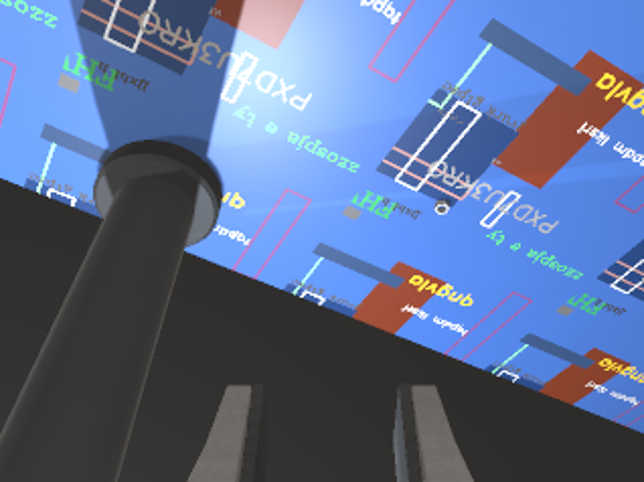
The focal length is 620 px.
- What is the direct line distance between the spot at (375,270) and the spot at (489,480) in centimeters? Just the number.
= 35.2
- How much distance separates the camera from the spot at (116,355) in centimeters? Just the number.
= 32.8
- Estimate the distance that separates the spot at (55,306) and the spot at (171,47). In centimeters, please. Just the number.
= 31.2
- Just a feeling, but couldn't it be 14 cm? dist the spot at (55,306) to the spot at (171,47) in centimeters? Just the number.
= 31.2
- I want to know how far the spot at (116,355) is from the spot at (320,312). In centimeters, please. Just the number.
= 44.5
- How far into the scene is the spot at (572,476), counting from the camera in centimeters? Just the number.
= 79.4
